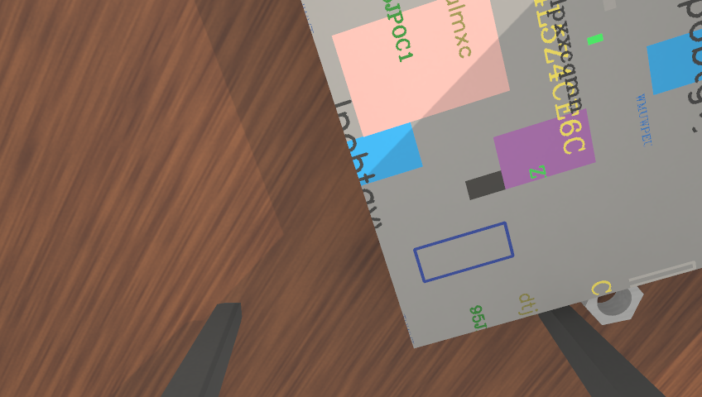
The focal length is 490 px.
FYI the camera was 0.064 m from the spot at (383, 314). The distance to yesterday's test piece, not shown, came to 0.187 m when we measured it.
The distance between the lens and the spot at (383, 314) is 0.064 m.
